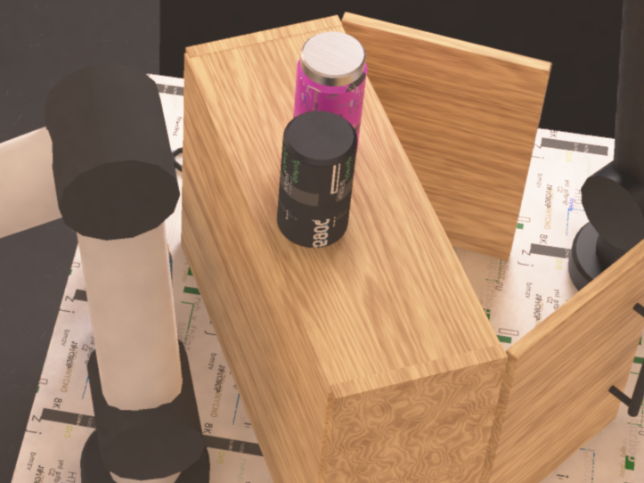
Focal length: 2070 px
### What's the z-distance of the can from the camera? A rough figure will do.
183 centimetres.

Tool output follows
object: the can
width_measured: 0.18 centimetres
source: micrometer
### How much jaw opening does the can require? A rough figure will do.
That 0.18 centimetres doesn't fit this picture. I'd estimate 6 centimetres.

